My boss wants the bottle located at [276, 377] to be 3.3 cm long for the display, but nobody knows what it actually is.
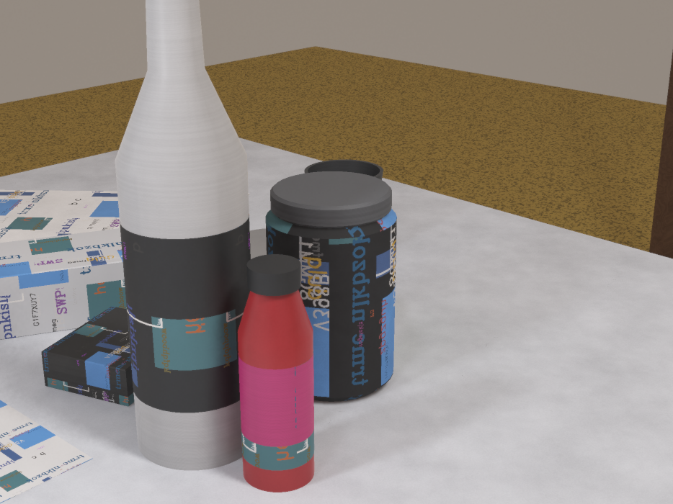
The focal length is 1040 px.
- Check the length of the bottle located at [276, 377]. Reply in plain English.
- The span of the bottle located at [276, 377] along its longest direction is 14 cm.
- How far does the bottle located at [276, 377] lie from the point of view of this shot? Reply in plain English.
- Seen from the camera, the bottle located at [276, 377] lies at a depth of 58 cm.
